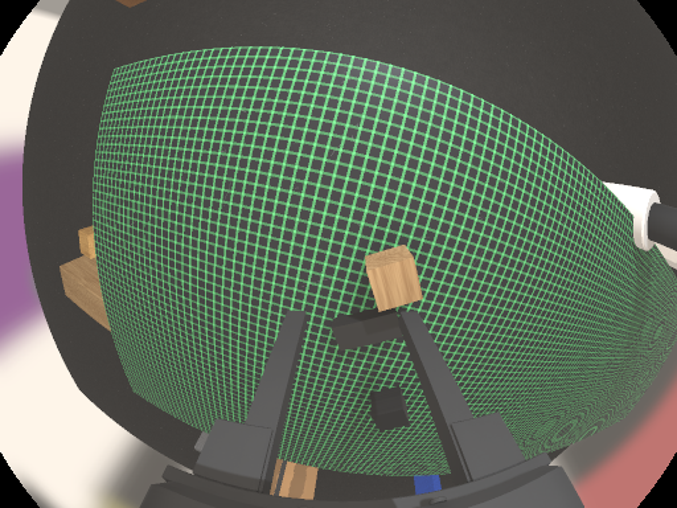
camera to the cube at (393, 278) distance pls Approximately 16.5 centimeters.
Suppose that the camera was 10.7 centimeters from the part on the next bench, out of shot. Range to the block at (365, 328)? It's 19.9 centimeters away.
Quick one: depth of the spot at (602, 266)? The spot at (602, 266) sits about 17.7 centimeters away.
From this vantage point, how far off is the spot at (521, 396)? Looks like 24.1 centimeters.
